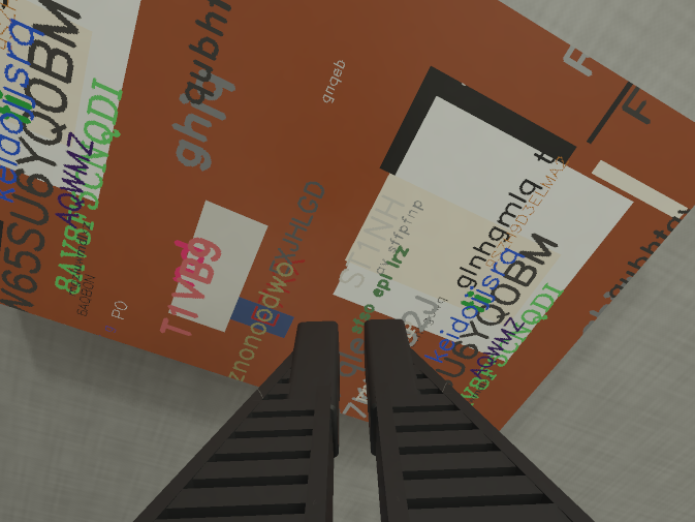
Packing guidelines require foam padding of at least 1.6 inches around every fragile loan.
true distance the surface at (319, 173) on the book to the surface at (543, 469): 9 inches
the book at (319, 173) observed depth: 5 inches
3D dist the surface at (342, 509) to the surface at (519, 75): 10 inches
